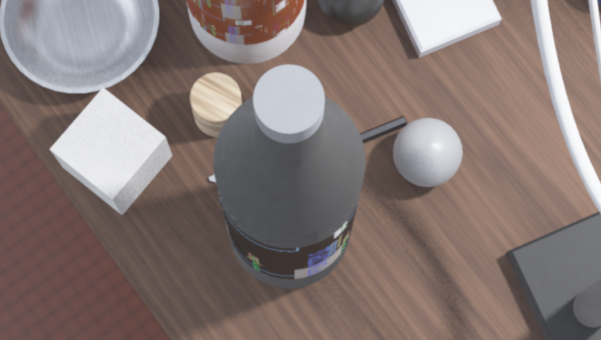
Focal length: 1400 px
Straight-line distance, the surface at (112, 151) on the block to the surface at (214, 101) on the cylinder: 7 cm.
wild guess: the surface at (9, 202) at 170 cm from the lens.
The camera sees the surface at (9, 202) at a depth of 158 cm.
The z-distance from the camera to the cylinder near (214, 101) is 86 cm.
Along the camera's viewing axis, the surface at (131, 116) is 84 cm out.
